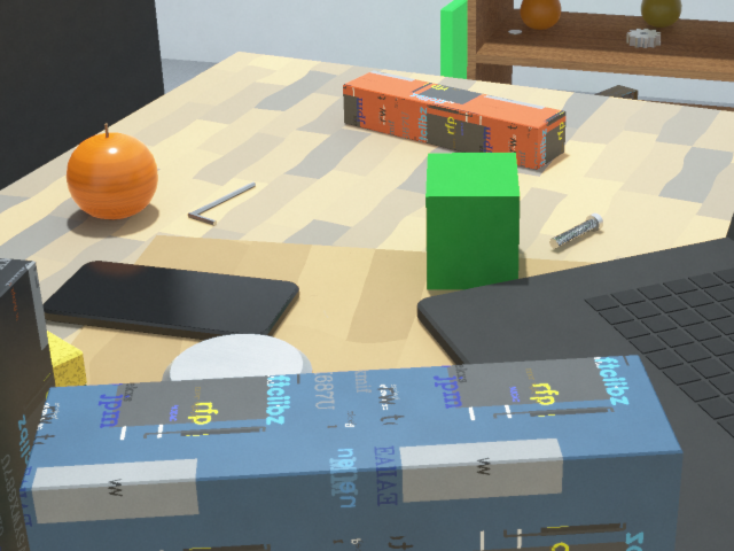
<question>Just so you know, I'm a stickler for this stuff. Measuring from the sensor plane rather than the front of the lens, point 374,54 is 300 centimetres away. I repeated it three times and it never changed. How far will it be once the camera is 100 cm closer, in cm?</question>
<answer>200 cm</answer>
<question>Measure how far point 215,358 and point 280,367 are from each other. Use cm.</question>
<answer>around 2.4 cm</answer>
